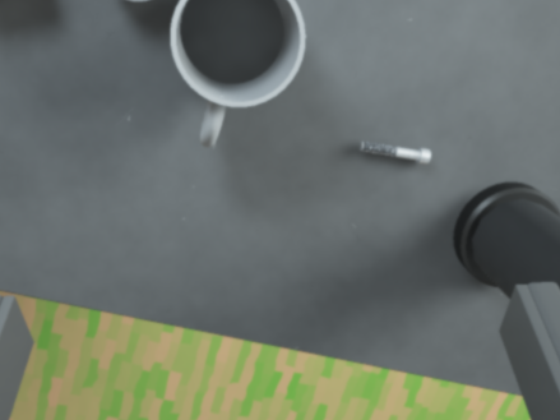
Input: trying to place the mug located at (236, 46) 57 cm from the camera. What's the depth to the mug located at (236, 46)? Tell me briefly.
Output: 46.6 cm from the camera.
